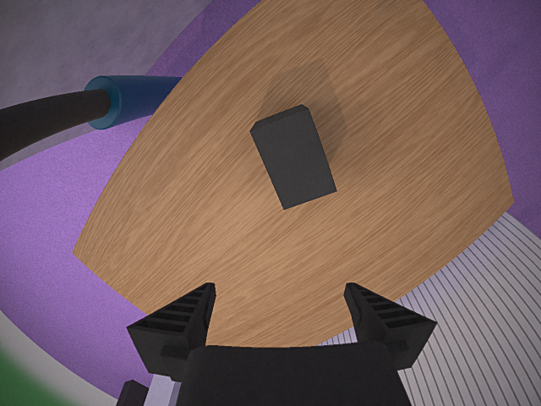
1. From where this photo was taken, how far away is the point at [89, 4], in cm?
approximately 31 cm
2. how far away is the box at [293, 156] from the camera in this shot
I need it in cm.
approximately 28.9 cm
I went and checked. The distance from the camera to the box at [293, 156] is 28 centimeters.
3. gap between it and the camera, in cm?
28 cm
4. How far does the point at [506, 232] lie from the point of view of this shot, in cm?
approximately 42.3 cm
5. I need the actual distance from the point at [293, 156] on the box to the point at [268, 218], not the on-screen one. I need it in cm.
approximately 15.1 cm
